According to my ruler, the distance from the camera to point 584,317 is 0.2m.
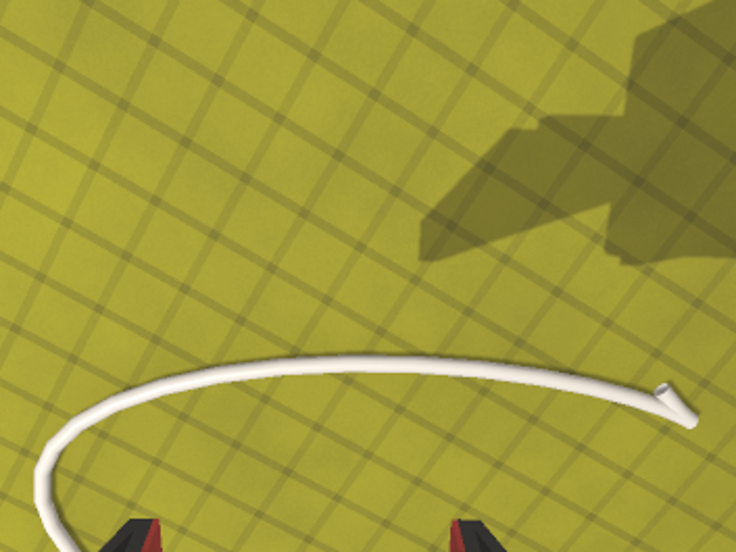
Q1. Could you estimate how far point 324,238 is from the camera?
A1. 0.193m

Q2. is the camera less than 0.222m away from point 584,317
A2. Yes

